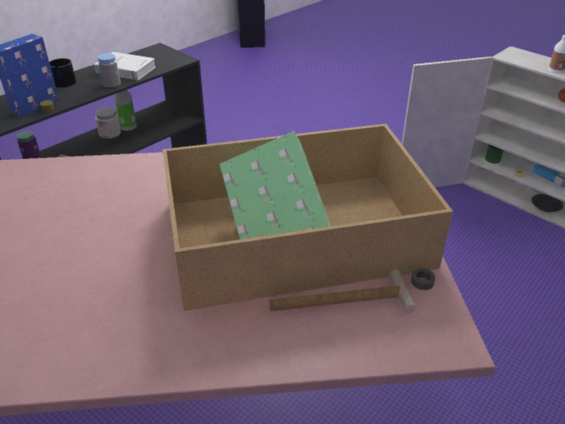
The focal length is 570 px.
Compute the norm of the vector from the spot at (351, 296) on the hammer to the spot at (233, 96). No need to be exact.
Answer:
2.73 m or so.
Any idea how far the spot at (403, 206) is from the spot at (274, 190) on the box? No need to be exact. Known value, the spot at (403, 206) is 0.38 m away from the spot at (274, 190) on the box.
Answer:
Using the given value, 0.38 m.
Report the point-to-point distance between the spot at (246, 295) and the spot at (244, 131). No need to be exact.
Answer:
It comes to 2.28 m.
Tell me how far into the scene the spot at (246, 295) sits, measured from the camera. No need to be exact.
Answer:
The depth is 1.27 m.
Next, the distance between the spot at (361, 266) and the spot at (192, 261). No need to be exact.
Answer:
Straight line: 0.38 m.
